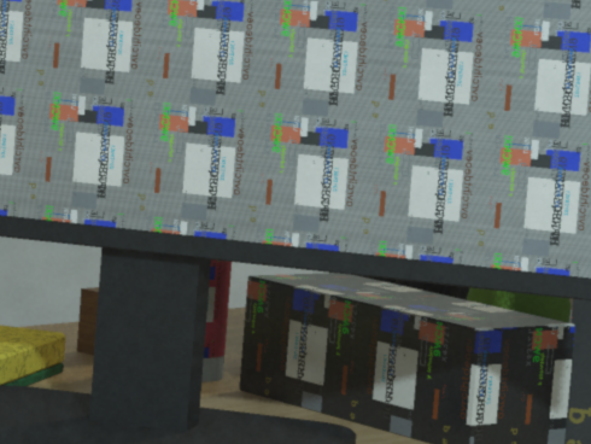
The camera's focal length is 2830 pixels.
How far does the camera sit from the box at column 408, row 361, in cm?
About 162 centimetres
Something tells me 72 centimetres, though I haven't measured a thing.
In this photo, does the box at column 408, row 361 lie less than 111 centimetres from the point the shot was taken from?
No
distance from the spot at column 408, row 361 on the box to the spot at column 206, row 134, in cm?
About 20 centimetres
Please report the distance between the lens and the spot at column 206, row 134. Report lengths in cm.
About 150 centimetres
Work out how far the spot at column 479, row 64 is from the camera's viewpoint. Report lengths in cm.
About 146 centimetres
